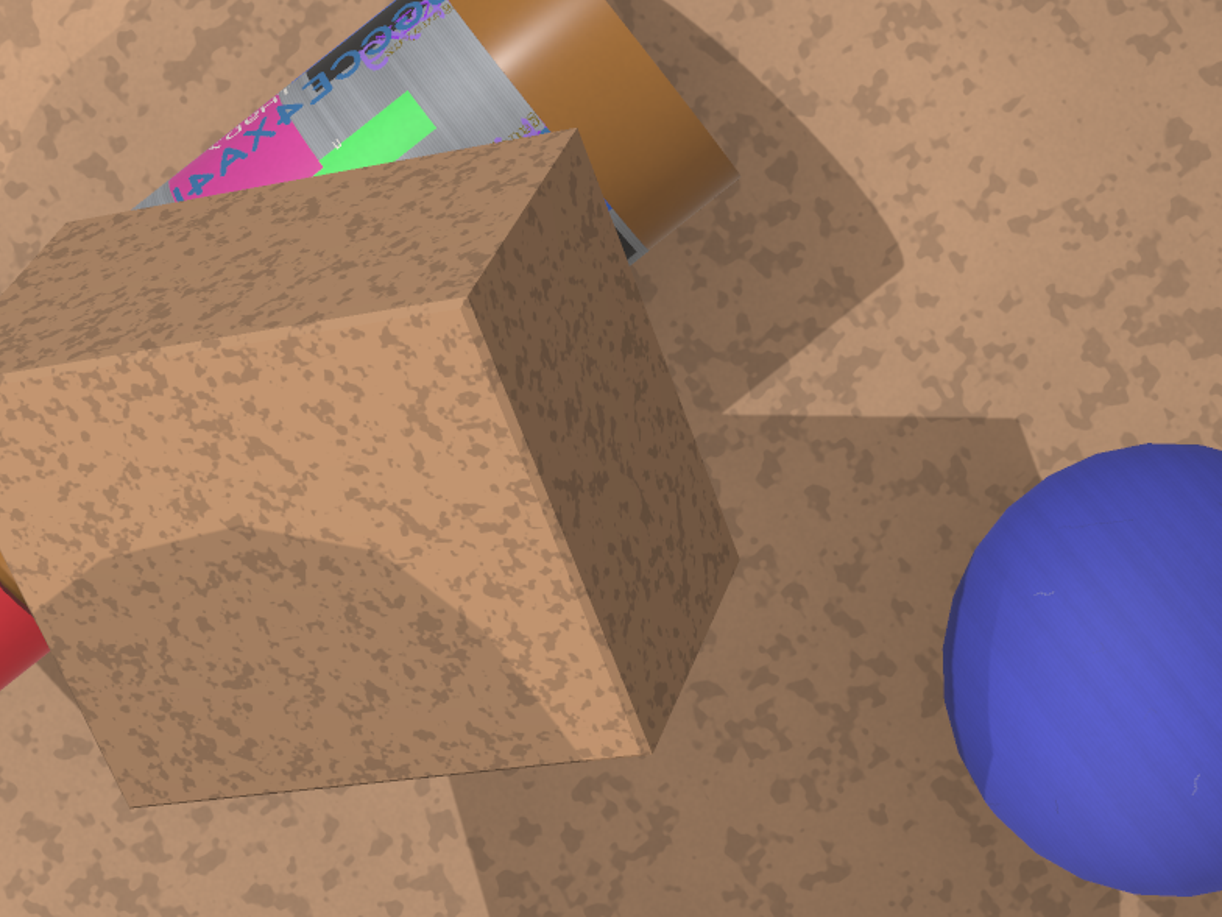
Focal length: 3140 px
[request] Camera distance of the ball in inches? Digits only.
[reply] 14.5
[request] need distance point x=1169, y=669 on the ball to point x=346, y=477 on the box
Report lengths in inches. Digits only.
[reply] 4
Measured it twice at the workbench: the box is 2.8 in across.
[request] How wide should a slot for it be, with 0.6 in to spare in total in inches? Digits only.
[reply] 3.4
